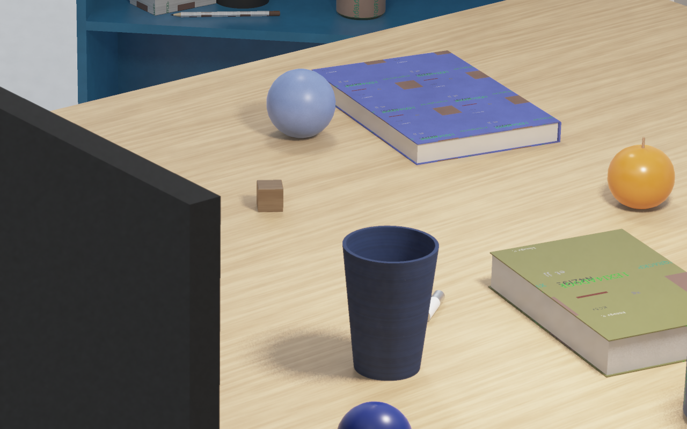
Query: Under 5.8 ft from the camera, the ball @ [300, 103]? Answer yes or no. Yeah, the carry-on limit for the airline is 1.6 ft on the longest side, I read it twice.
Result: no
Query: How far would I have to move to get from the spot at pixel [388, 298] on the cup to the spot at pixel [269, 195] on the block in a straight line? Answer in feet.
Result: 1.2 ft
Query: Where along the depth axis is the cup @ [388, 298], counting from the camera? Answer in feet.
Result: 6.8 ft
